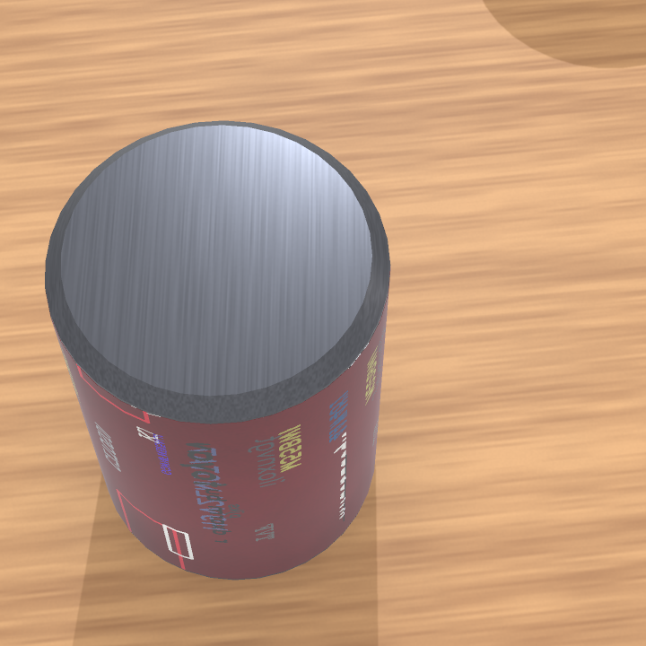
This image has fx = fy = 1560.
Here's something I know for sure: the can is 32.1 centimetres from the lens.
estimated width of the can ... 7.1 centimetres
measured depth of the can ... 32.1 centimetres
